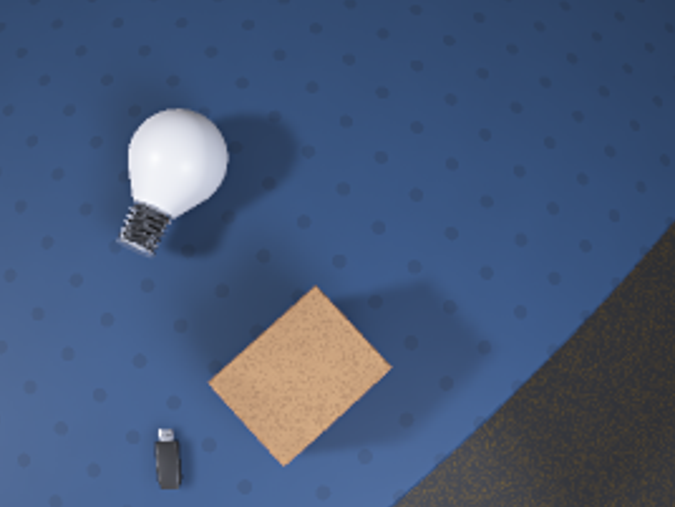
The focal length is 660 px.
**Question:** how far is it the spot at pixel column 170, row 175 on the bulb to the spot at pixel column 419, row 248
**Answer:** about 6.3 in

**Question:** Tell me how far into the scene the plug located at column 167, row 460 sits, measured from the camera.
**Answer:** about 14.4 in

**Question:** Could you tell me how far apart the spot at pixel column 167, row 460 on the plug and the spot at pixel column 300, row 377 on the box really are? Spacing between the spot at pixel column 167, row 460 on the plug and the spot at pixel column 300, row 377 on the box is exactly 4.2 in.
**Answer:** 4.2 in

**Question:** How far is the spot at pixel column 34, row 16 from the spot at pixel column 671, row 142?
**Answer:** about 18.6 in

